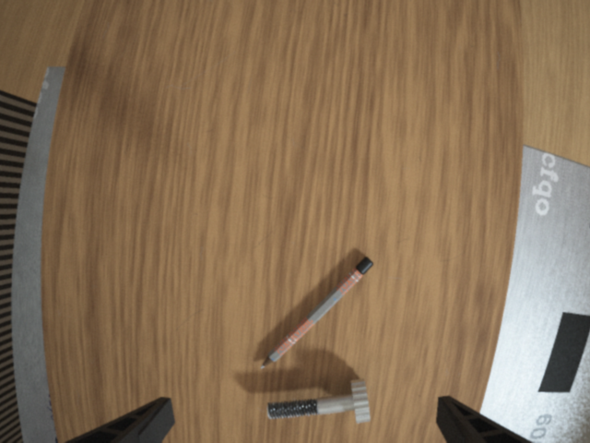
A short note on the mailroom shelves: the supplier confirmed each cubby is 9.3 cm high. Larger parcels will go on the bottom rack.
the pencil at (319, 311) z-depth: 22.8 cm
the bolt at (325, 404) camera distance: 21.7 cm
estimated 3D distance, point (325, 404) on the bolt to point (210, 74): 22.6 cm
